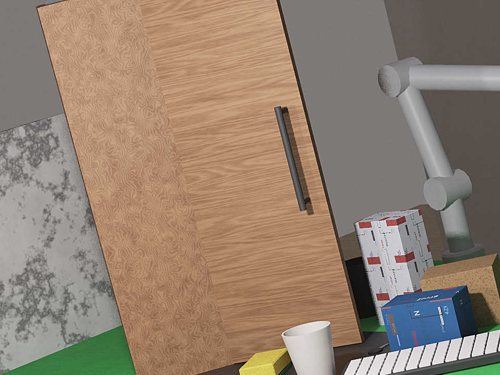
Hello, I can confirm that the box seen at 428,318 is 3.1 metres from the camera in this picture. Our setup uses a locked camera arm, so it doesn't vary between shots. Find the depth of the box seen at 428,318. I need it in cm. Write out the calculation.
Distance ≈ 310.0 cm (as stated)
Answer: 310.0 cm
